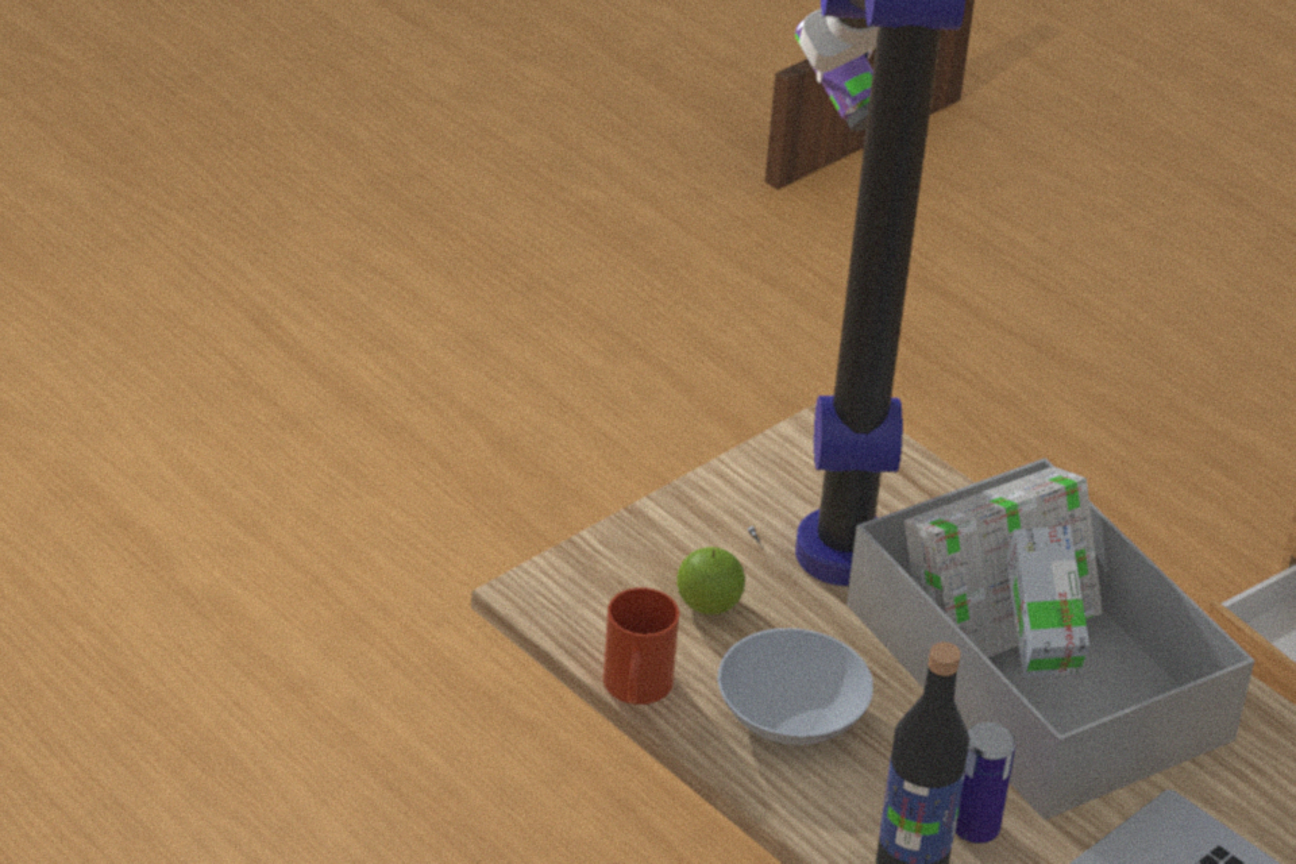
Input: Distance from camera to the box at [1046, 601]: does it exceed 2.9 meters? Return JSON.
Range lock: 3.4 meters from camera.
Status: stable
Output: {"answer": true}
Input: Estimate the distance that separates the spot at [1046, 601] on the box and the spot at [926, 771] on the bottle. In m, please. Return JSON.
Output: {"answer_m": 0.3}
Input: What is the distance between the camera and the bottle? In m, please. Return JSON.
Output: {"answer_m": 3.2}
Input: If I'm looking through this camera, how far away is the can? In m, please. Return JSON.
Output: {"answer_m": 3.3}
